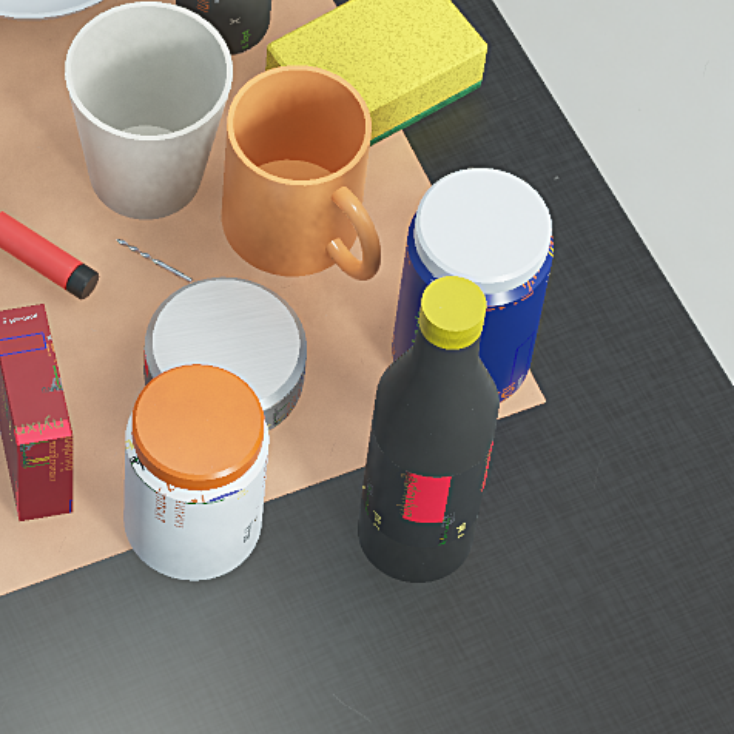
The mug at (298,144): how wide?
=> Close to 0.07 m.
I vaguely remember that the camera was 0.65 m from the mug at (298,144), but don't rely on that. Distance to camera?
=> It's roughly 2.06 m from the lens.
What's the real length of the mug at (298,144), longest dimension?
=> Maybe 0.11 m.
